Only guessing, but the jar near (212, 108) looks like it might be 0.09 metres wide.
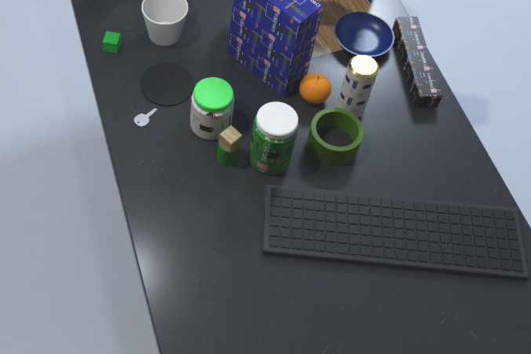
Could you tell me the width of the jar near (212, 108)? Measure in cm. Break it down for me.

Distance ~ 144.9 cm
Endpoints: (191, 107), (232, 109)
Size in the image = sqrt((232 - 191)**2 + (109 - 107)**2) = 41 px
Focal length ~ 820 px
True size = distance * size in the image / focal length = 144.9 * 41 / 820 = 7.2 cm
